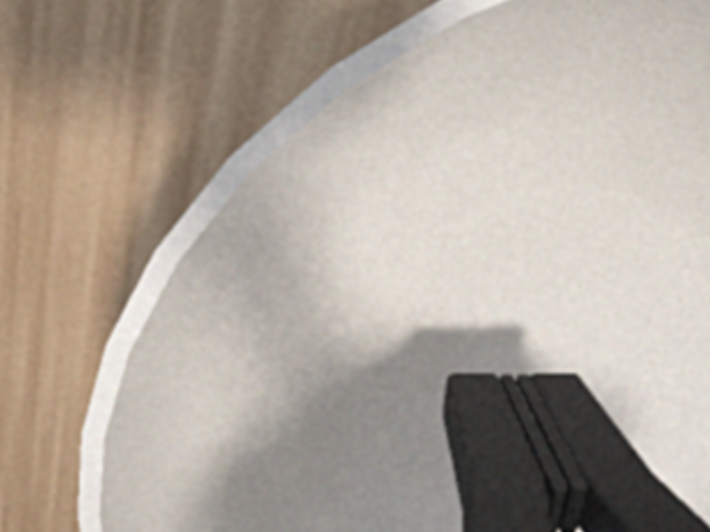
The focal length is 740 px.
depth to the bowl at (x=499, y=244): 15 cm.
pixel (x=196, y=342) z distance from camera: 12.1 cm.
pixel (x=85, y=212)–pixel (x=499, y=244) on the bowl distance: 8.2 cm.
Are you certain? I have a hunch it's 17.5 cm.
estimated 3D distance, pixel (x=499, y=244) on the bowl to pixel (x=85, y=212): 8.2 cm.
